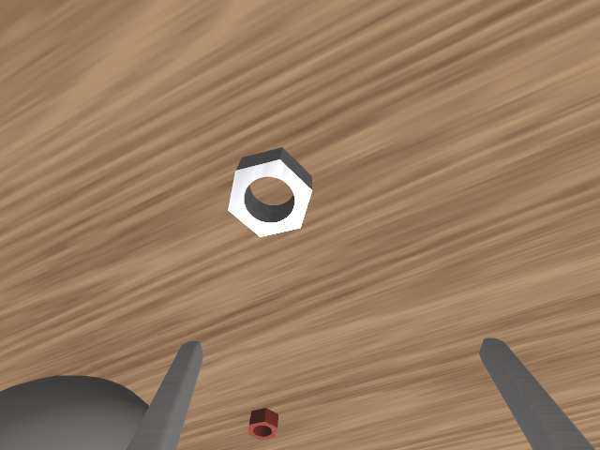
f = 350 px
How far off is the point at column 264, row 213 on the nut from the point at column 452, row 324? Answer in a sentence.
They're about 65 mm apart.

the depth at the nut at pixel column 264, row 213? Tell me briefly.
79 mm.

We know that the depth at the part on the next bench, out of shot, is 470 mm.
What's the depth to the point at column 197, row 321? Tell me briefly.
Depth: 101 mm.

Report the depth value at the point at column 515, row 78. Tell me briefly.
Roughly 68 mm from the viewpoint.

